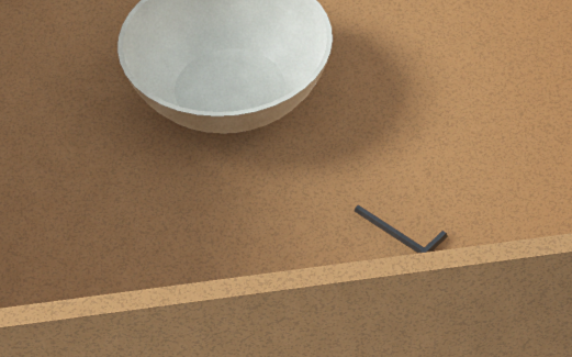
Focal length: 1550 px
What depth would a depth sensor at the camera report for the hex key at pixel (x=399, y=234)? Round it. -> 86 centimetres or so.
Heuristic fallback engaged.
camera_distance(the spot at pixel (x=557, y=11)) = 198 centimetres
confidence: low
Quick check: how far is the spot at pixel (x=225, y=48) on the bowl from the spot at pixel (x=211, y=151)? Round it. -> Roughly 8 centimetres in a straight line.
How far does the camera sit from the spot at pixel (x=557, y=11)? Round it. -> Estimated at 98 centimetres.
